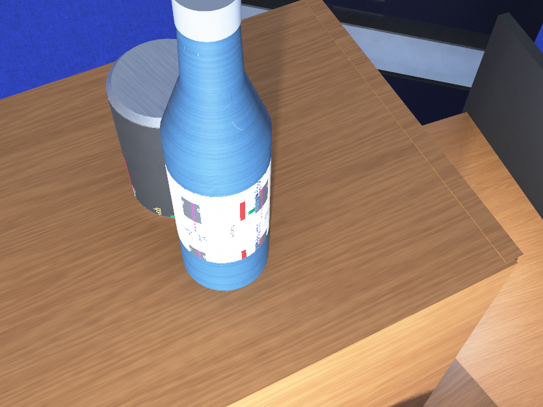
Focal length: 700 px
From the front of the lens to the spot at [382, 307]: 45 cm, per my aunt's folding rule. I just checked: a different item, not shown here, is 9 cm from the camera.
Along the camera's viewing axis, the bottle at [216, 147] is 33 cm out.
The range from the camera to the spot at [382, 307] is 45 cm.
